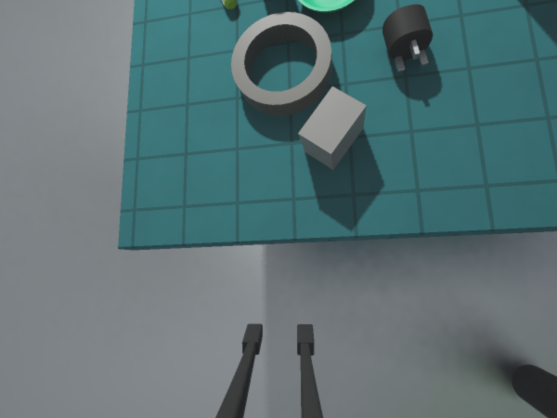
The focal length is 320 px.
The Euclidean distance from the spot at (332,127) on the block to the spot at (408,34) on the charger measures 11.2cm.
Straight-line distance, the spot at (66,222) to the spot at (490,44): 129cm.
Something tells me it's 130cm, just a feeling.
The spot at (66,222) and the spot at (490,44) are 129cm apart.
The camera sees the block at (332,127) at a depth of 27.9cm.
